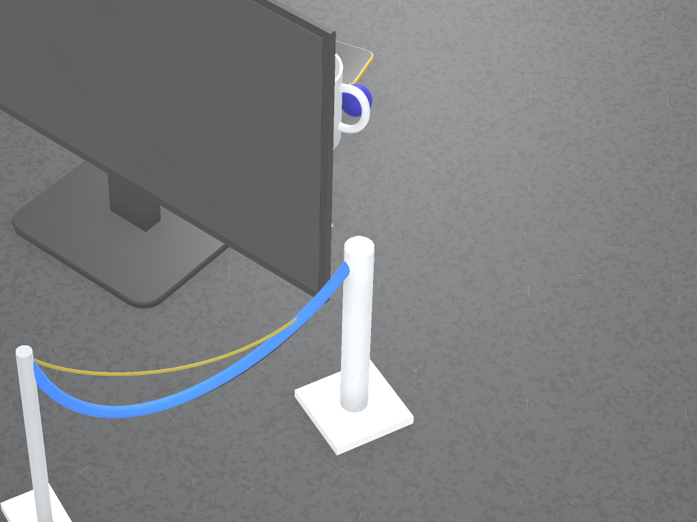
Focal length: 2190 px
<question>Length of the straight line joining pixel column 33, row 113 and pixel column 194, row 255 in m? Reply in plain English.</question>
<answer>Just about 0.24 m.</answer>
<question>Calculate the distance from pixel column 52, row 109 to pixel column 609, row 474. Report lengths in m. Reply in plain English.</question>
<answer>roughly 0.74 m</answer>
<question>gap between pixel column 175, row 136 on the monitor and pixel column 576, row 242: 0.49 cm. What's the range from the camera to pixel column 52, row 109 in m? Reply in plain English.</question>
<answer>That's 2.44 m.</answer>
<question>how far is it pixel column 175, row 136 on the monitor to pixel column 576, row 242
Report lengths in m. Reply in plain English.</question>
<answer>That 0.49 cm doesn't fit this picture. I'd estimate 0.49 m.</answer>
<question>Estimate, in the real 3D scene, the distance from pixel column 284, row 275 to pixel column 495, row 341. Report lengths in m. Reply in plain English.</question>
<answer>That's roughly 0.25 m.</answer>
